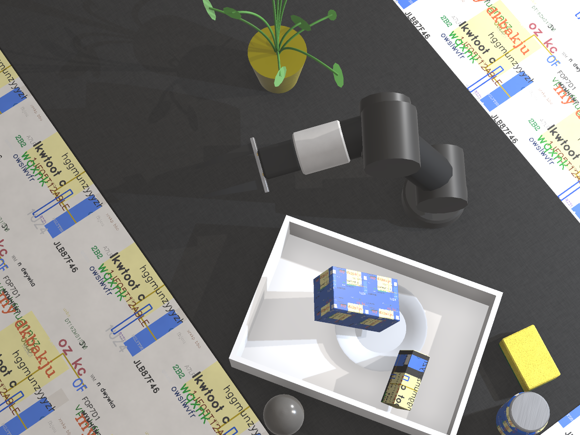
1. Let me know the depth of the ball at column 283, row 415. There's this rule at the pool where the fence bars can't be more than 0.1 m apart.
1.75 m
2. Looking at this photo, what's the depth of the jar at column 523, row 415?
1.69 m
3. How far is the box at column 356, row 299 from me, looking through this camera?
1.75 m
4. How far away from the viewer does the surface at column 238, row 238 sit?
1.91 m
